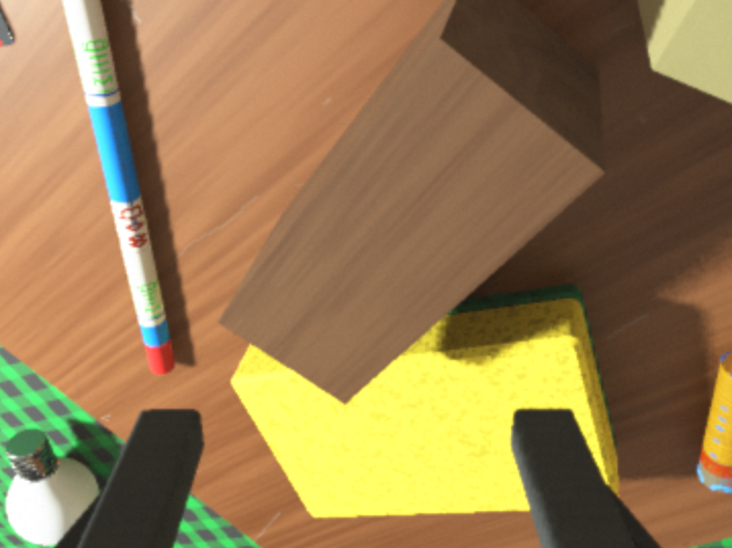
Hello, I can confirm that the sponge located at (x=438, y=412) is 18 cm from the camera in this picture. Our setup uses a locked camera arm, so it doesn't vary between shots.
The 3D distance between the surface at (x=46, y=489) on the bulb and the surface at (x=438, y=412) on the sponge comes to 15 cm.
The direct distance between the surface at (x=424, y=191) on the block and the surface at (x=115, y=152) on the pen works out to 9 cm.
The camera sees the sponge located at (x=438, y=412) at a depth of 18 cm.
